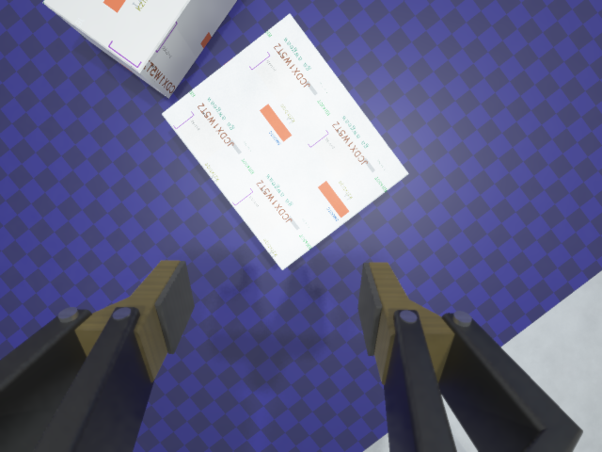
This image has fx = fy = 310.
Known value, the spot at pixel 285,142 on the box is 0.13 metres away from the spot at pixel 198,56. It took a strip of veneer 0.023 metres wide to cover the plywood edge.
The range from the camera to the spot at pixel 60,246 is 0.31 metres.
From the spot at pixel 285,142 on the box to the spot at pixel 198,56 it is 0.13 metres.
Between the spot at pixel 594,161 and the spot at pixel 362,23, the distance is 0.26 metres.
